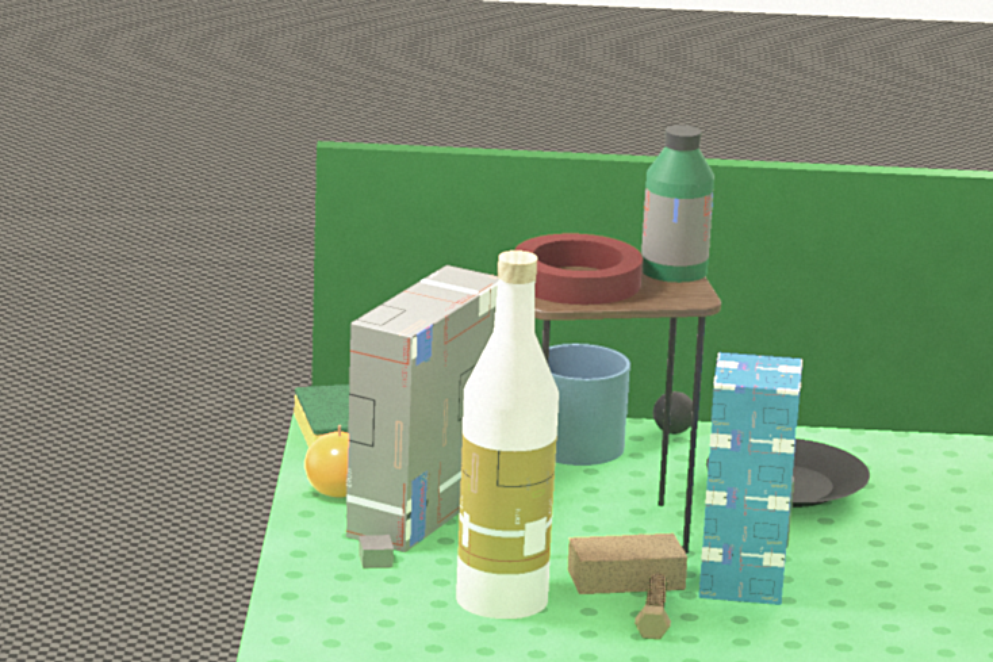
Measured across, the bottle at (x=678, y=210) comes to 0.05 meters.
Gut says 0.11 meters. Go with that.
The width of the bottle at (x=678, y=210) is 0.05 meters.
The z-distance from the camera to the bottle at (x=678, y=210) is 2.78 meters.
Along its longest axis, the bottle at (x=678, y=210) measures 0.13 meters.
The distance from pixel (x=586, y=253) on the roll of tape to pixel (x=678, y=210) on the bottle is 0.09 meters.
